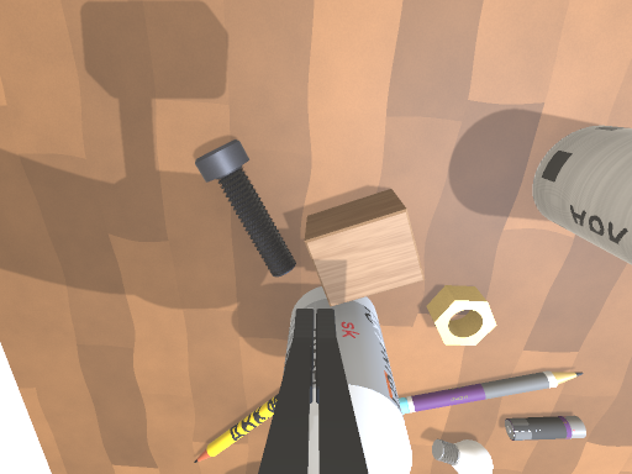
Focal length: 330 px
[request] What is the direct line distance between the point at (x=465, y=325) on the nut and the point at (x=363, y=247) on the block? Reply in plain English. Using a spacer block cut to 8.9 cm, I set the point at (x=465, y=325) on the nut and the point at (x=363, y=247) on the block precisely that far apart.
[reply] It's 8.9 cm.
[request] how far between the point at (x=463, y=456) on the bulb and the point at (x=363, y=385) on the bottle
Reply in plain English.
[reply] Straight line: 14.5 cm.
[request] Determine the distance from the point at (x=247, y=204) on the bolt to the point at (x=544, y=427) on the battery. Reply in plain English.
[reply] 22.5 cm
